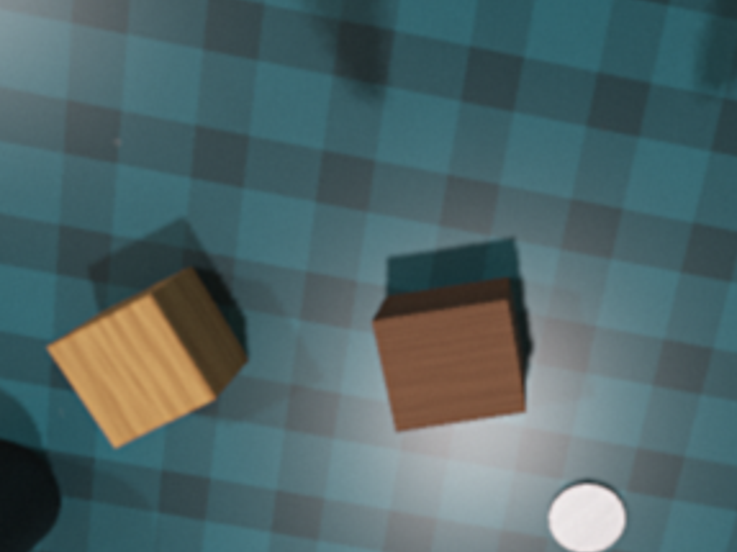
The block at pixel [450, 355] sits 0.229 m from the camera.
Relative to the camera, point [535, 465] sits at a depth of 0.257 m.
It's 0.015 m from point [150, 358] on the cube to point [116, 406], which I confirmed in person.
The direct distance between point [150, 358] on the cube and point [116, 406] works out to 0.015 m.
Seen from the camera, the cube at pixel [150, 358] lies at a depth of 0.231 m.
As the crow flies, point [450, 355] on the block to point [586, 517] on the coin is 0.066 m.
